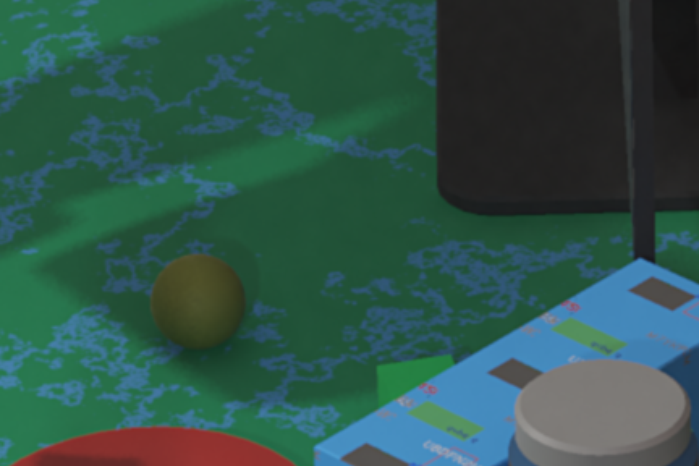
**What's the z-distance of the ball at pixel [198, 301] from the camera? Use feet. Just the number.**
8.1

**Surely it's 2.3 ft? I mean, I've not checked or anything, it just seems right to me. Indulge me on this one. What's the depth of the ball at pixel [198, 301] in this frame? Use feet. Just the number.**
8.1

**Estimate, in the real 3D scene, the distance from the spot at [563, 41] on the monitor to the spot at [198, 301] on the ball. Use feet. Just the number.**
1

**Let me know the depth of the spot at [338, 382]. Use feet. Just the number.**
8

